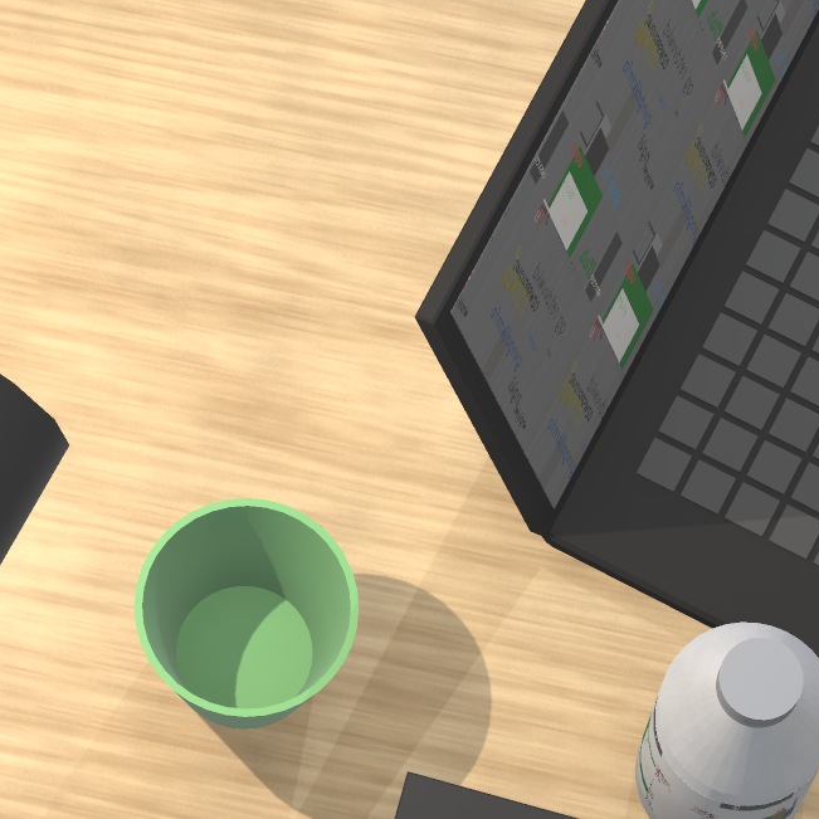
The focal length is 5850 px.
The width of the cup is 0.09 m.
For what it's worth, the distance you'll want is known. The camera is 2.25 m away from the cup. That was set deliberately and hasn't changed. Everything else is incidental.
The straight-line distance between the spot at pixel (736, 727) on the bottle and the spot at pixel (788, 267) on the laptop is 0.25 m.
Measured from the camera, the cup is 2.25 m away.
